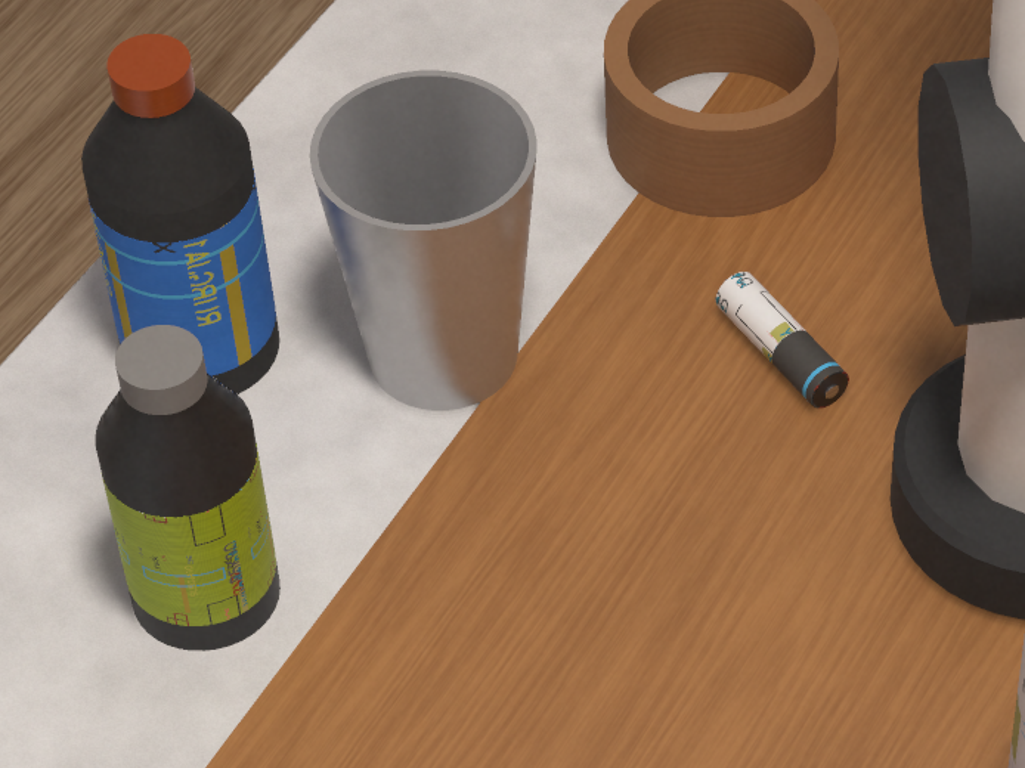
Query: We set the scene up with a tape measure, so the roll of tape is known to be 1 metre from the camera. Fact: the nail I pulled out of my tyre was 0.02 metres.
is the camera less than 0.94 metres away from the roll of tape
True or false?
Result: false
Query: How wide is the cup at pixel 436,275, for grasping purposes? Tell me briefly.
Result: The cup at pixel 436,275 has a width of 0.05 metres.
